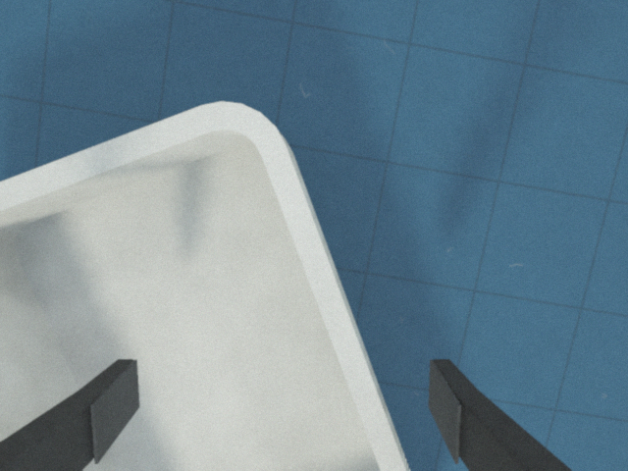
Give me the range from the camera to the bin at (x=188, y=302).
Around 190 mm.

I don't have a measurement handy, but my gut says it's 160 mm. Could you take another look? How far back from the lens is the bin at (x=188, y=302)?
Around 190 mm.

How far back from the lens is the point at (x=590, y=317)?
Around 195 mm.

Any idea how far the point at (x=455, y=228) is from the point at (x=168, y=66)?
Around 130 mm.

